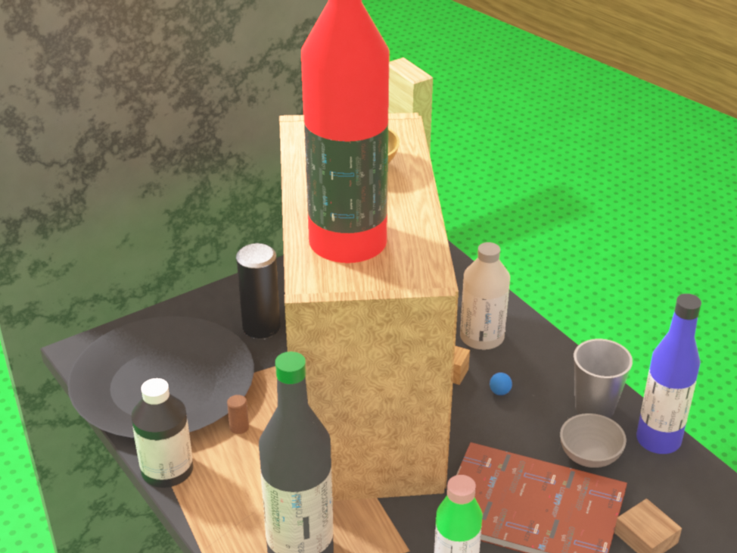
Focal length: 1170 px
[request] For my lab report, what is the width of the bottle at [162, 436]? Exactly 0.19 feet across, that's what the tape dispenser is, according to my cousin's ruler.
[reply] ~0.2 feet
